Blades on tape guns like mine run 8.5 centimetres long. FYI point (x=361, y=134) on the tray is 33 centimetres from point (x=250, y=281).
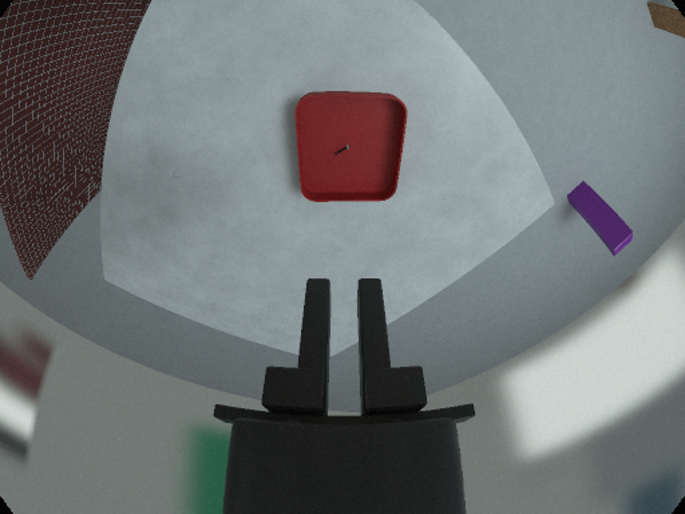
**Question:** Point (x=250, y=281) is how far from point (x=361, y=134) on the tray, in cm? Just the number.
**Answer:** 33

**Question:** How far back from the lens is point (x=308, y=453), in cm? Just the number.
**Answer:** 6.2

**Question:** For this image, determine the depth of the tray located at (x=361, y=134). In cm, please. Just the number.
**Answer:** 28.3

